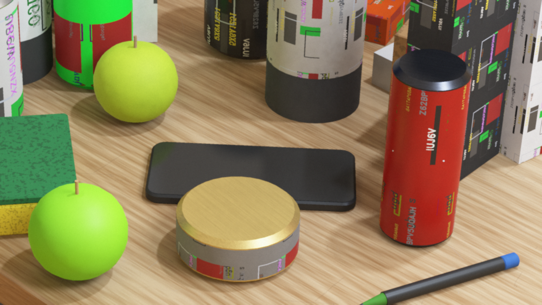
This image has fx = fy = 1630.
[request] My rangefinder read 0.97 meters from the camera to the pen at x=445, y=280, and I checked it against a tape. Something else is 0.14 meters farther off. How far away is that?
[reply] 1.11 meters
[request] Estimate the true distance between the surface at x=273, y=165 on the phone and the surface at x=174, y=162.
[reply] Approximately 0.065 meters
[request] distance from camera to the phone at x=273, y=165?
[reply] Approximately 1.069 meters
